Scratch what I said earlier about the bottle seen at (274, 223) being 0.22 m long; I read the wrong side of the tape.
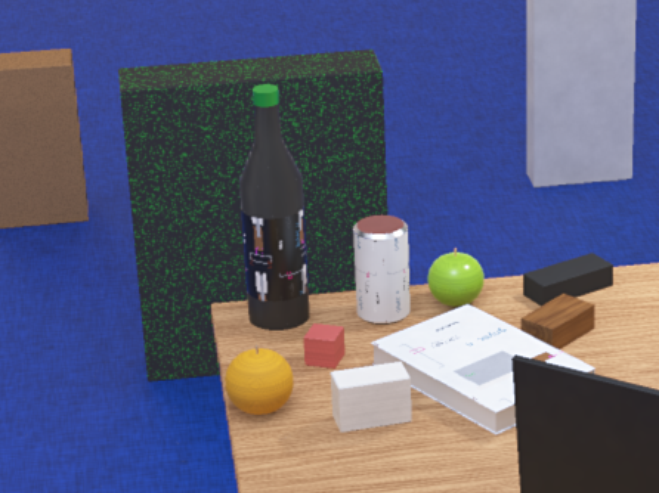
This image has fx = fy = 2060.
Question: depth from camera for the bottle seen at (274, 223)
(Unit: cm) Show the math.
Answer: Real size ≈ 30.6 cm
Opposite edges: (264, 84), (280, 329)
Apparent size = √((280 - 264)² + (329 - 84)²) = 246 px
Depth = focal length · real size / apparent size = 2060 · 30.6 / 246 = 256.2 cm
